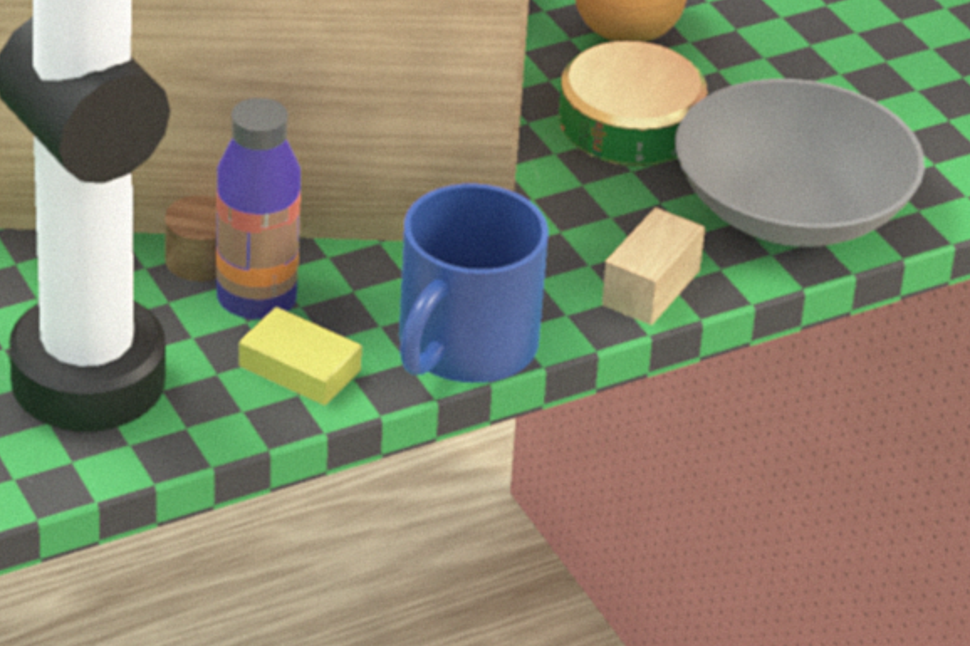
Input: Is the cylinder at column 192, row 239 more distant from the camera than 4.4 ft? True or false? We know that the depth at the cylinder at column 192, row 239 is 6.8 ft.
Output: true
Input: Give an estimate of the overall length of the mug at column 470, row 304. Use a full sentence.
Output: Along its longest axis, the mug at column 470, row 304 measures 0.4 ft.
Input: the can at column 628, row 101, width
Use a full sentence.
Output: Edge to edge, the can at column 628, row 101 spans 0.3 ft.
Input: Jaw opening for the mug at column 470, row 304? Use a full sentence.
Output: For the mug at column 470, row 304, the width is 0.3 ft.
